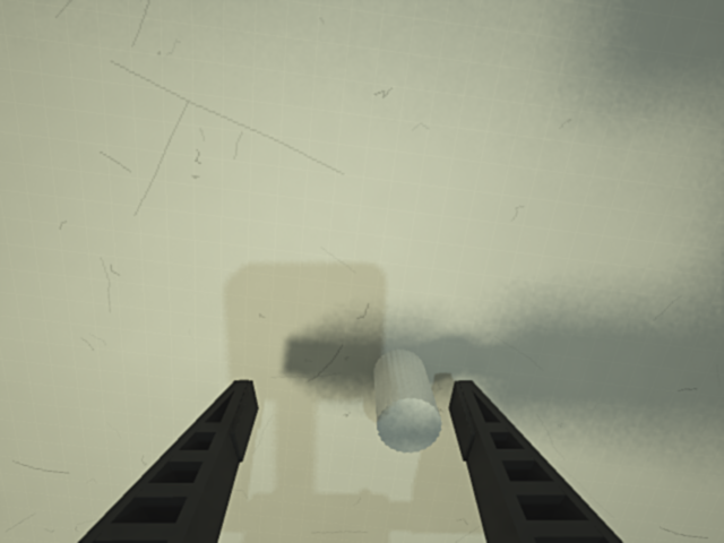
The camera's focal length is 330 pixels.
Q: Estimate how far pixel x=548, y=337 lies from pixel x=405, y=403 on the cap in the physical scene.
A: roughly 0.065 meters
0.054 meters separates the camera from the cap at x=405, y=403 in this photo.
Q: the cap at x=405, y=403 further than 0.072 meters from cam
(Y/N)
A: N
